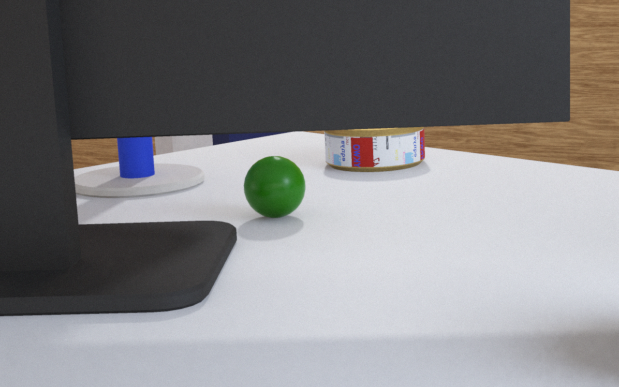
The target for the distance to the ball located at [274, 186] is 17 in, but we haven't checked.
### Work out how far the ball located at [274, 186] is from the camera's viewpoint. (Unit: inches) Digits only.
30.1

